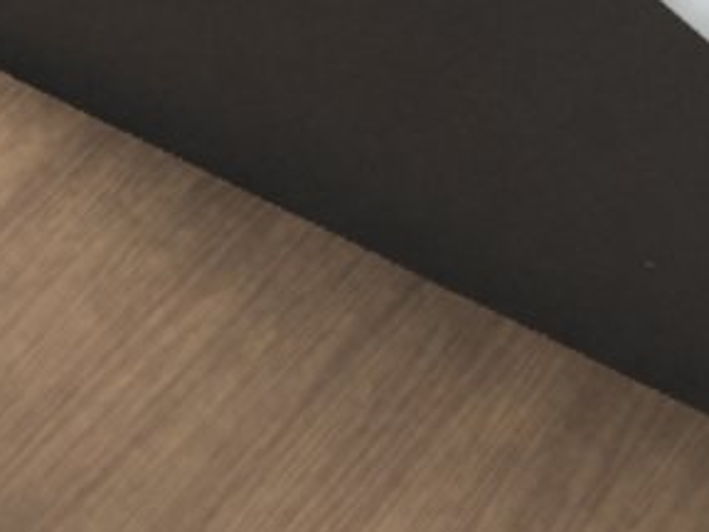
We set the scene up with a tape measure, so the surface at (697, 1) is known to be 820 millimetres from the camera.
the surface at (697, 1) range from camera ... 820 millimetres
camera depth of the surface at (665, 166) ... 1227 millimetres
